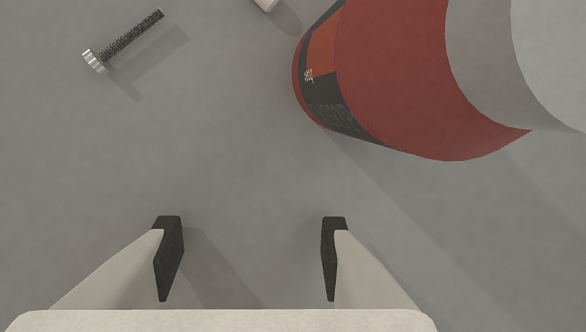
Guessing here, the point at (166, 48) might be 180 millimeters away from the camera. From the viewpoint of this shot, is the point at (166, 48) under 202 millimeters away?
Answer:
yes
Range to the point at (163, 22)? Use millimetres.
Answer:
133
